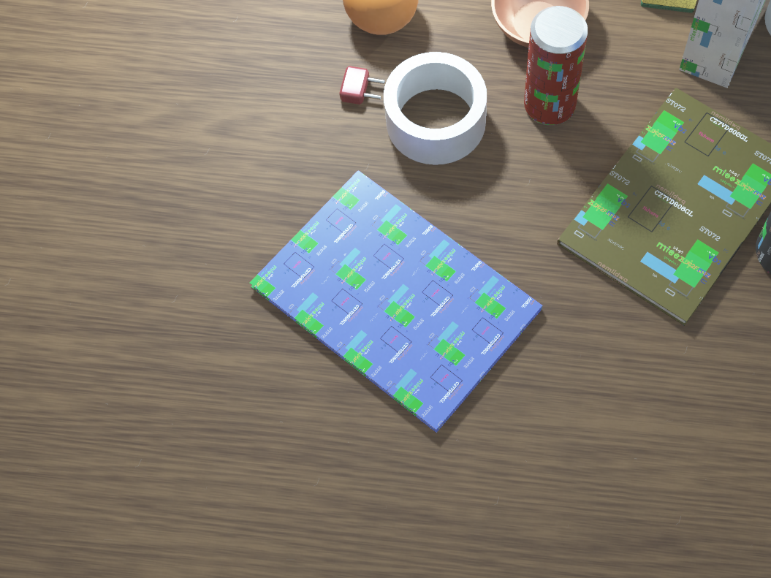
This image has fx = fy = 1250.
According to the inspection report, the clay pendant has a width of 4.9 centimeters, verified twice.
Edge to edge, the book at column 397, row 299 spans 15.8 centimeters.
